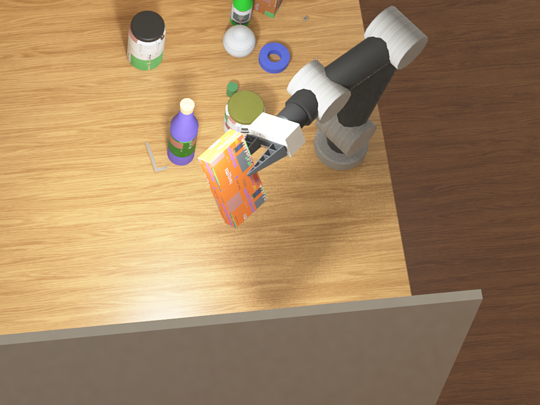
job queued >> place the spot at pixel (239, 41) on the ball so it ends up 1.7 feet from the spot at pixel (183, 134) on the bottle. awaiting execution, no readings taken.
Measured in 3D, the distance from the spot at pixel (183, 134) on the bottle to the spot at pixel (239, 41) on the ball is 1 foot.
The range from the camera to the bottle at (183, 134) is 16.5 feet.
